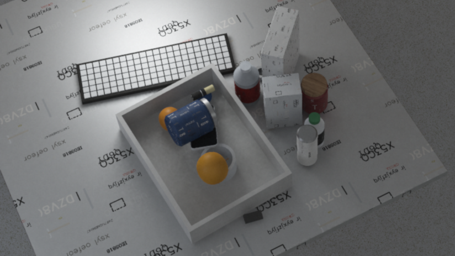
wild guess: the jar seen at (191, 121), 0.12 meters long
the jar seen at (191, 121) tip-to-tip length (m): 0.13
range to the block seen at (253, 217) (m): 2.62
